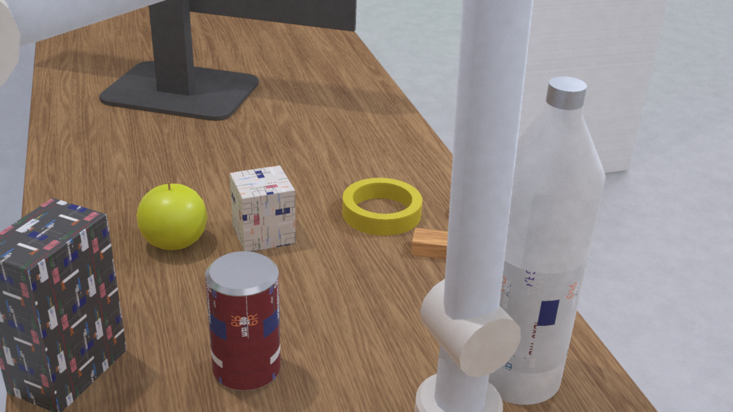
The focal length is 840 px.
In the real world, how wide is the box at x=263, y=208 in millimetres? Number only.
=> 78
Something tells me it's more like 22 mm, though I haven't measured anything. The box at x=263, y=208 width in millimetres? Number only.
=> 78
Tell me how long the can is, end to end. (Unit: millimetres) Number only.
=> 133
